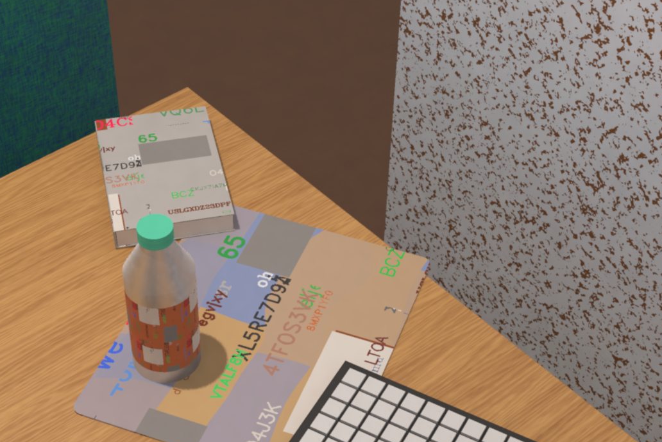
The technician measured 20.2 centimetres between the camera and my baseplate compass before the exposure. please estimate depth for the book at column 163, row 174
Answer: About 132.2 centimetres
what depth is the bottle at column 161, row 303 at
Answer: About 108.6 centimetres
